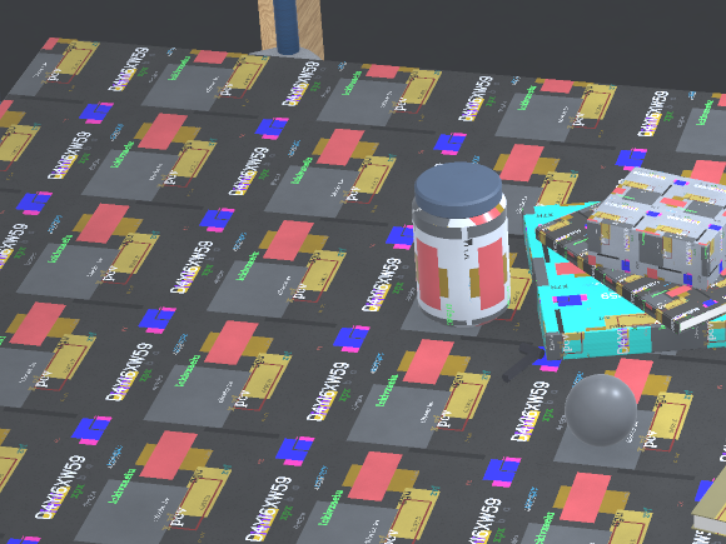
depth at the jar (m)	2.78
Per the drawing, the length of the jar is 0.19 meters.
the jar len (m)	0.19
